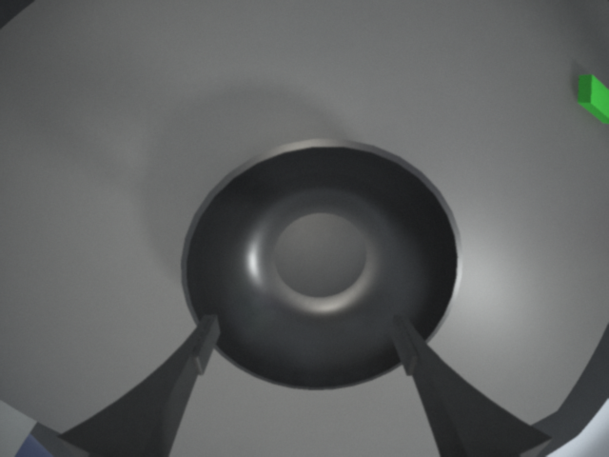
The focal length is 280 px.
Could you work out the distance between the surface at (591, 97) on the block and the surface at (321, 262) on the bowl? 257 mm.
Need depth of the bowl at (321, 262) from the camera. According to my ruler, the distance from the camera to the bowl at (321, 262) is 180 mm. 180 mm.
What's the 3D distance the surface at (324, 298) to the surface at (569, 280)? 262 mm.
